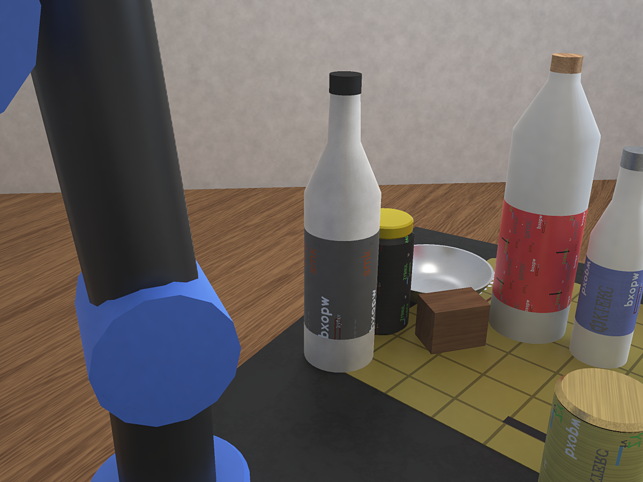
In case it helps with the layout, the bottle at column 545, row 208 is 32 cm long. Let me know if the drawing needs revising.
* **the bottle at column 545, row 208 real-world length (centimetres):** 32
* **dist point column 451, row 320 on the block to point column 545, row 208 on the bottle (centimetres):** 15.6
